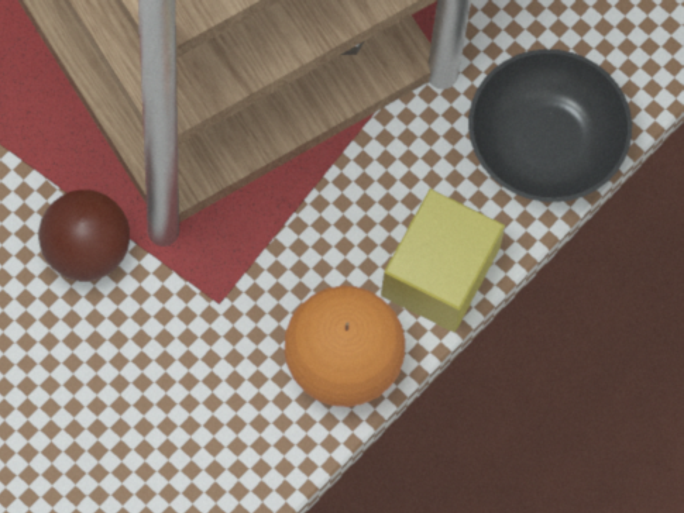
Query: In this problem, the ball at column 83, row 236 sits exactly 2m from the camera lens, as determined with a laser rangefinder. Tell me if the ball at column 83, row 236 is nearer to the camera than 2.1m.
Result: Yes
